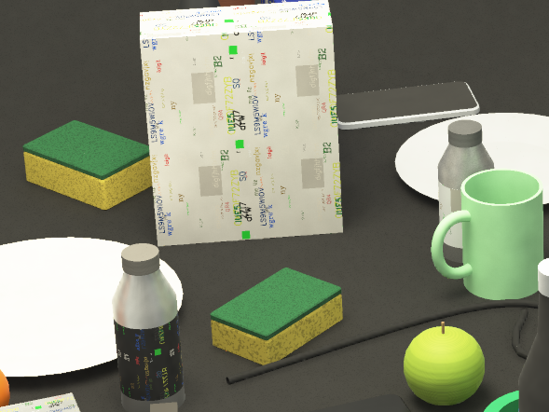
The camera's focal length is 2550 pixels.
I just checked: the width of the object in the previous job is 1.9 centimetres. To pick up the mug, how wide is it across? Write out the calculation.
Depth ≈ 218.9 cm
Opposite edges: (433, 234), (542, 234)
Size in pixels = 542 − 433 = 109 px
True size = depth × size in pixels ÷ focal length = 218.9 × 109 ÷ 2550 = 9.4 cm
